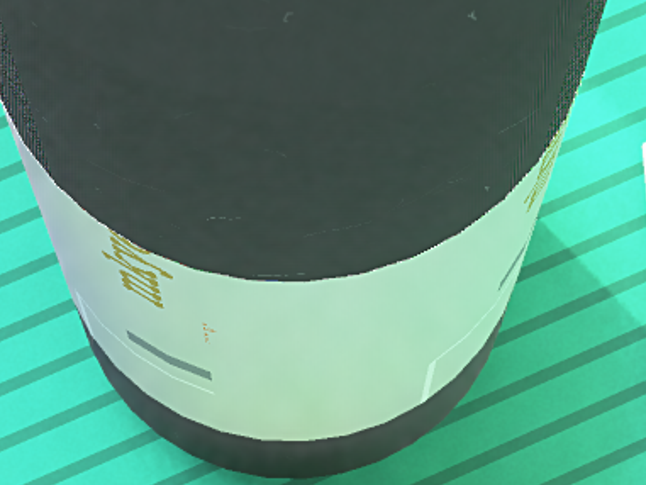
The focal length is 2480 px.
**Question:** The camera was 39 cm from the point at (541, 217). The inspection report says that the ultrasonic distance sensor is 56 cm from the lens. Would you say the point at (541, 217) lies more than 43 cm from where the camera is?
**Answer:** No.

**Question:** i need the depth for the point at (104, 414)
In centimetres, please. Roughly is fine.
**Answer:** 38 cm.

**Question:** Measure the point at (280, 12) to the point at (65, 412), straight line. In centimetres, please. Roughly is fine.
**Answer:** 19 cm.

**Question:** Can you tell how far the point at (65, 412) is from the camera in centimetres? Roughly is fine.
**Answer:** 38 cm.

